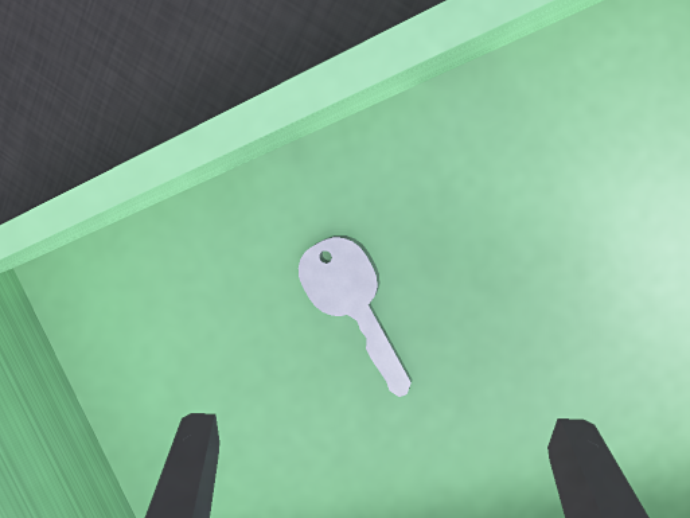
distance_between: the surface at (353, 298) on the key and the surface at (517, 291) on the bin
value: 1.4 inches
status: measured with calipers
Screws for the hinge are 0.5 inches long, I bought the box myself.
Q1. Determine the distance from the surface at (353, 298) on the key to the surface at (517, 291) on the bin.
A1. 1.4 inches

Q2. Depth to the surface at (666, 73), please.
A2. 4.6 inches

